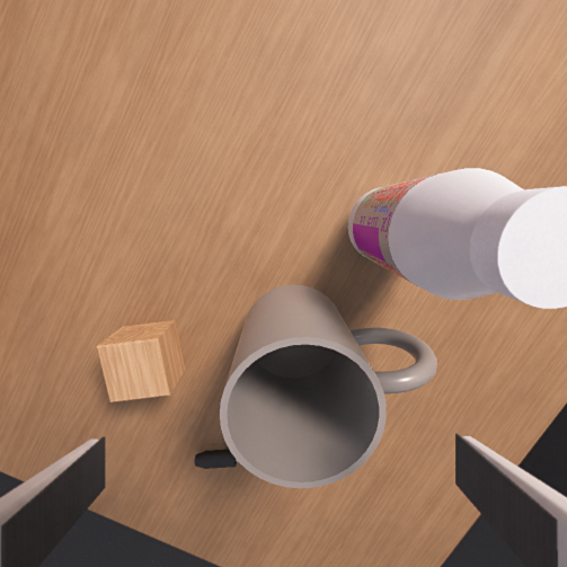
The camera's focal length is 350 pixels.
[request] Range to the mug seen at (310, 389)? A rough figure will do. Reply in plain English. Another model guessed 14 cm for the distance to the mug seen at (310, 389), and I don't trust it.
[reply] It's roughly 22 cm from the lens.
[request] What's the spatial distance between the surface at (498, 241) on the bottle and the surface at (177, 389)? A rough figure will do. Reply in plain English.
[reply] Roughly 22 cm.
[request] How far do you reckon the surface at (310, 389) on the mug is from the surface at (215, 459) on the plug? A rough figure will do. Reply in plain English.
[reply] I'd say 9 cm.
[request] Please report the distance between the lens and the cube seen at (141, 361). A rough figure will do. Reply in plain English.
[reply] It's about 20 cm away.
